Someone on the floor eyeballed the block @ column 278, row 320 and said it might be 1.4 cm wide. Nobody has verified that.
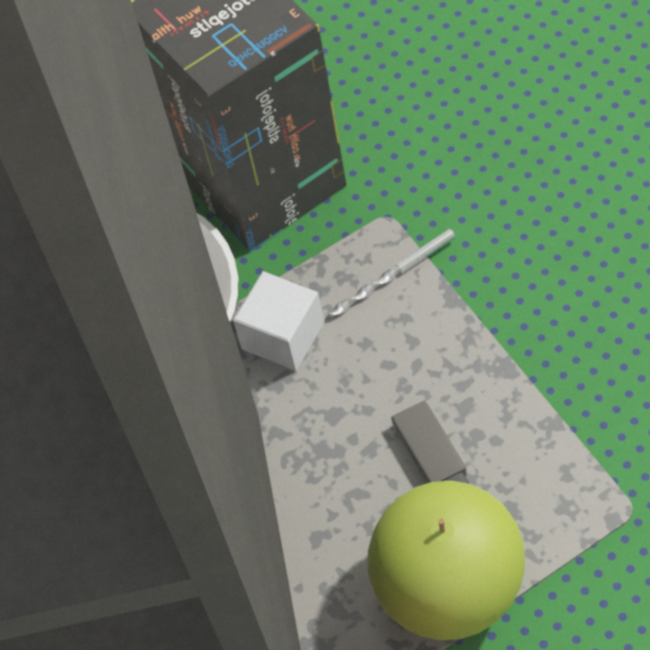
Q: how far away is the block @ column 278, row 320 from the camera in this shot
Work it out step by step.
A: True size ~ 3.9 cm
Edges: (242, 305), (316, 335)
Apparent size = sqrt((316 - 242)**2 + (335 - 305)**2) = 80 px
Focal length ~ 1840 px
Distance from the camera = focal length * true size / apparent size = 1840 * 3.9 / 80 = 89.7 cm
